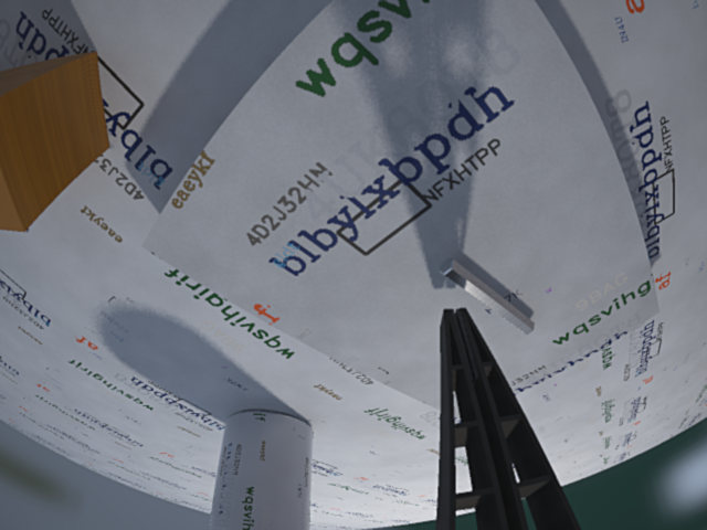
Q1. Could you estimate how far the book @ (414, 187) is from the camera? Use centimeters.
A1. About 10.8 cm from the camera.

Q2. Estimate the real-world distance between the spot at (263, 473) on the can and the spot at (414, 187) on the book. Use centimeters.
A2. It's about 21.3 cm.

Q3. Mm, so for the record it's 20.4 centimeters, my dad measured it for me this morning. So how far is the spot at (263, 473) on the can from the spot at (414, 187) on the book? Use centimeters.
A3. The answer is 20.4 cm.

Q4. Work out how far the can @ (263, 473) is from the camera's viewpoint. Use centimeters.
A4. The depth is 20.5 cm.

